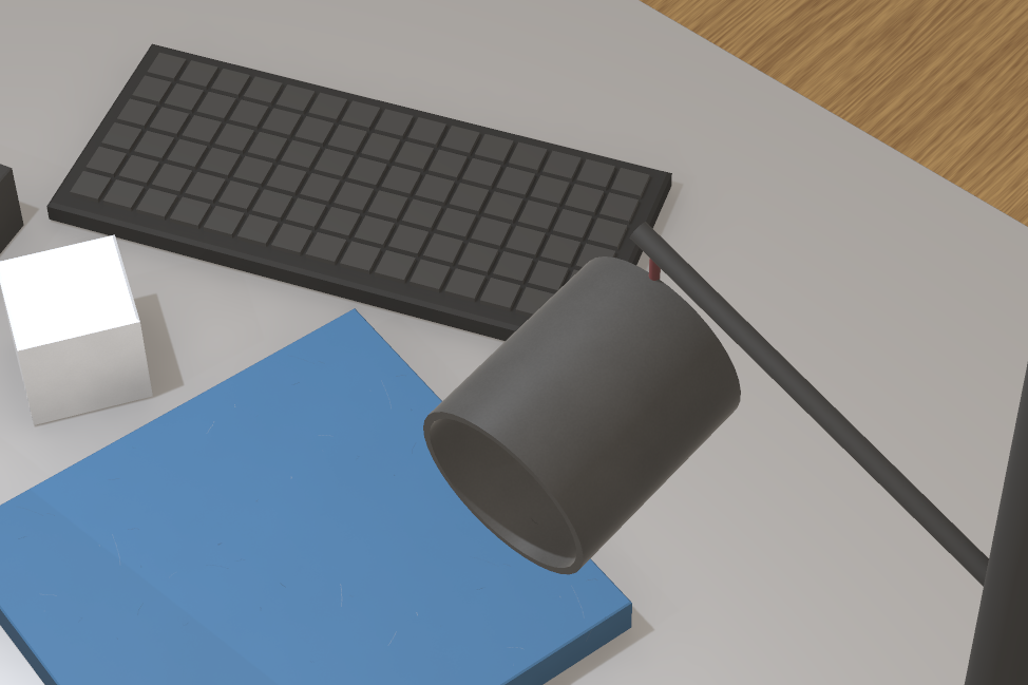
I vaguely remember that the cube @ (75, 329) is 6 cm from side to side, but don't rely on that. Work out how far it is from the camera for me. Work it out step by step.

Real span ≈ 6.0 cm
Endpoints: (14, 343), (137, 314)
Apparent span = √((137 - 14)² + (343 - 314)²) = 126 px
Focal length ≈ 2750 px
Depth = focal length · real span / apparent span = 2750 · 6.0 / 126 = 131.0 cm
